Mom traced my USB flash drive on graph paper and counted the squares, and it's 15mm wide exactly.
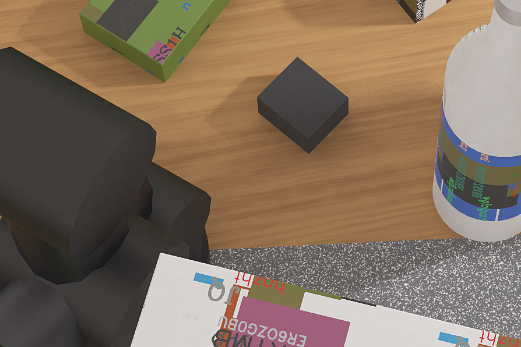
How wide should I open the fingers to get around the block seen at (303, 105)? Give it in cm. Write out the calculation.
Depth: about 137.4 cm
Opposite edges: (273, 80), (332, 129)
Apparent size = sqrt((332 - 273)^2 + (129 - 80)^2) = 77 px
Focal length: about 1960 px
True size = depth * apparent size / focal length = 137.4 * 77 / 1960 = 5.4 cm
